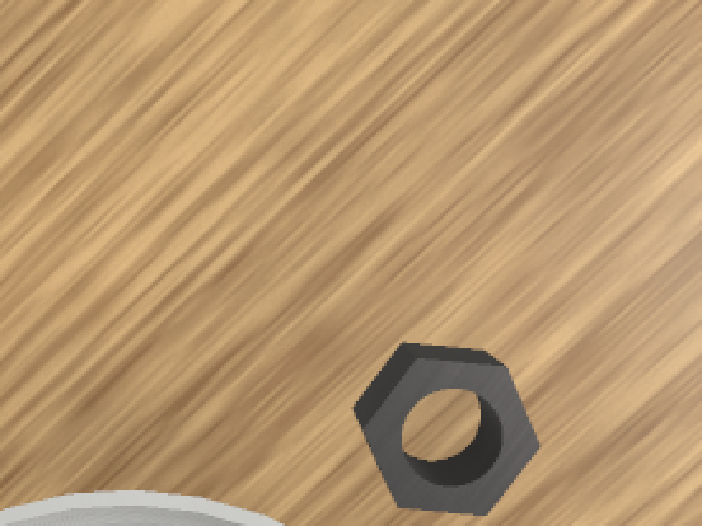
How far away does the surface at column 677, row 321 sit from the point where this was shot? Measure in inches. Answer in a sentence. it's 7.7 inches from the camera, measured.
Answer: The camera is 7.7 inches from the surface at column 677, row 321.
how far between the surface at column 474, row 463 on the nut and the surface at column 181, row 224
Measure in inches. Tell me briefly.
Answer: 2.7 inches
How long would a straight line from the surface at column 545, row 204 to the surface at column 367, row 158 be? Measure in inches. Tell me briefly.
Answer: 1.3 inches
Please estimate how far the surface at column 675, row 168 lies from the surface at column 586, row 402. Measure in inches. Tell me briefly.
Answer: 1.8 inches
